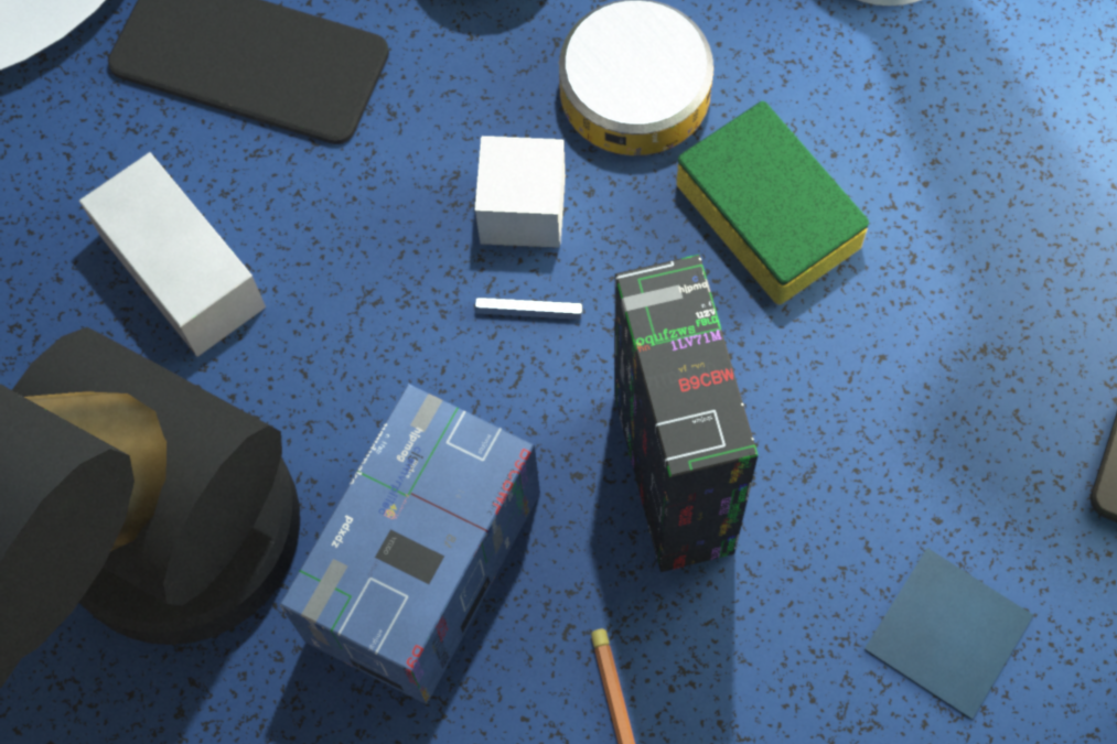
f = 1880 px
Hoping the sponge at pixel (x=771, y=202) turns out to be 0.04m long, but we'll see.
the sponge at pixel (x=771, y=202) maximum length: 0.1m.
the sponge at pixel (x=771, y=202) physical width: 0.07m.
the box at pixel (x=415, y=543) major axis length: 0.13m.
